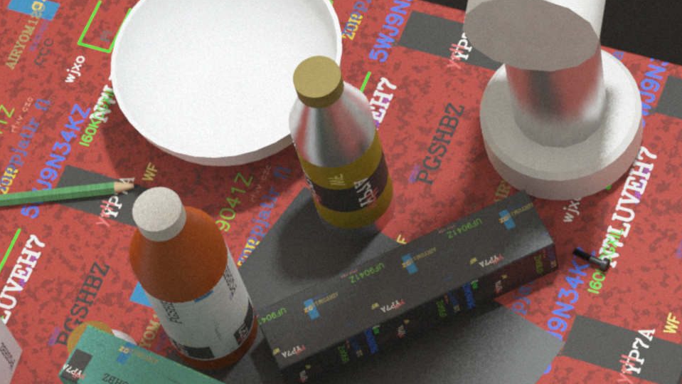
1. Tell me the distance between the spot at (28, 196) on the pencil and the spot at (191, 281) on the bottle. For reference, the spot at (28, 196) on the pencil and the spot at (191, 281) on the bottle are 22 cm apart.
The stated value is 22 cm.
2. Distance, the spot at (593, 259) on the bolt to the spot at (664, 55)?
40 cm
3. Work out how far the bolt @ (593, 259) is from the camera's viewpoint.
The camera is 143 cm from the bolt @ (593, 259).
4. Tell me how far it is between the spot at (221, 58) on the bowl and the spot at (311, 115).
Straight line: 21 cm.
